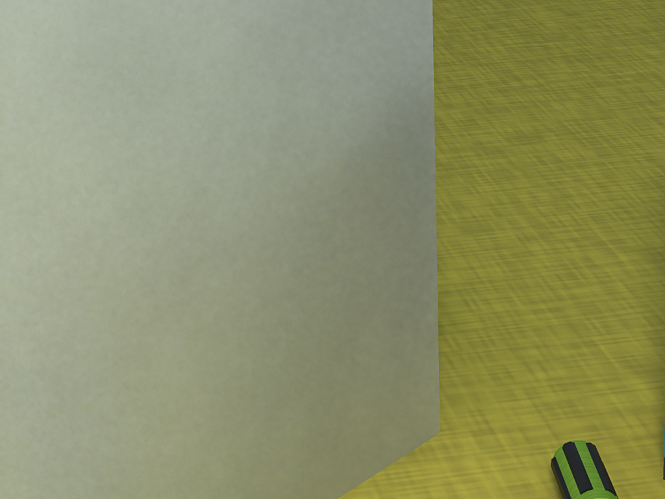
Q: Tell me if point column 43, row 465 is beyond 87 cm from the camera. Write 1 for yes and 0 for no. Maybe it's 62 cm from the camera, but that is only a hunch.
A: 0
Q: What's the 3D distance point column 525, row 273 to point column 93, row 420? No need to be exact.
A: The direct distance between point column 525, row 273 and point column 93, row 420 works out to 40 cm.
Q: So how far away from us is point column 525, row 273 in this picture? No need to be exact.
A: Point column 525, row 273 has a depth from the camera of 101 cm.
